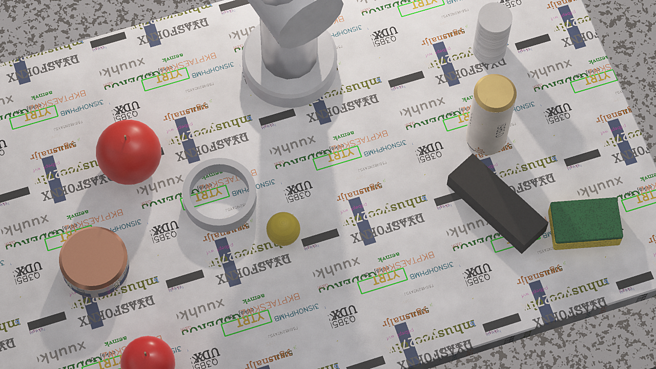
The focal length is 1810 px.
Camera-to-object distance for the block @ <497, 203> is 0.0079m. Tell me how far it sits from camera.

I think there's been a mix-up: it looks like 2.29m, not 0.0079m.

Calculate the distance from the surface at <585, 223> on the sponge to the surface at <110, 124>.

Roughly 0.61m

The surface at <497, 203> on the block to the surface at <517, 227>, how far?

Roughly 0.04m

